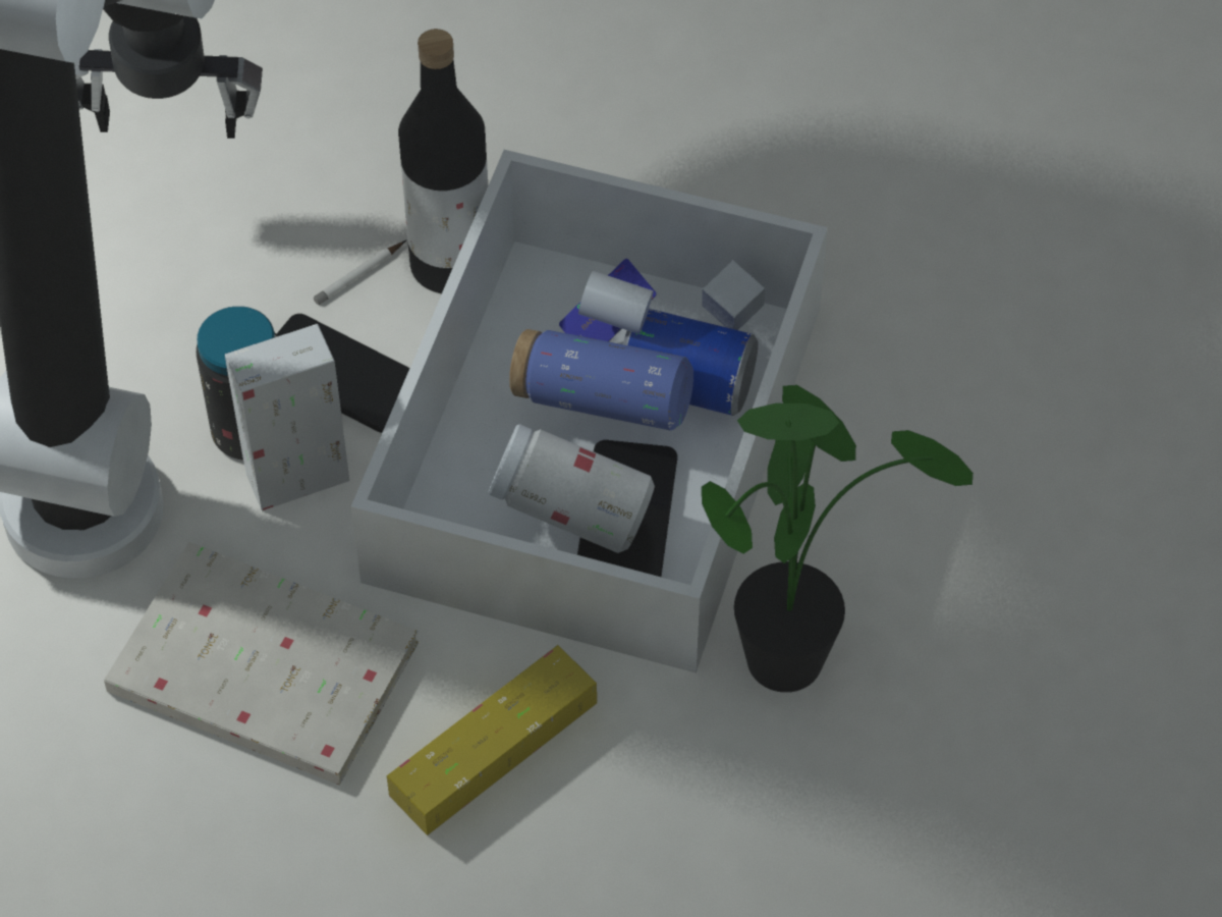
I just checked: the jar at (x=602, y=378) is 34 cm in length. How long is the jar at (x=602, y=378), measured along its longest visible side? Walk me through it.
Physical span = 34.0 cm (from the question)
Answer: 34.0 cm
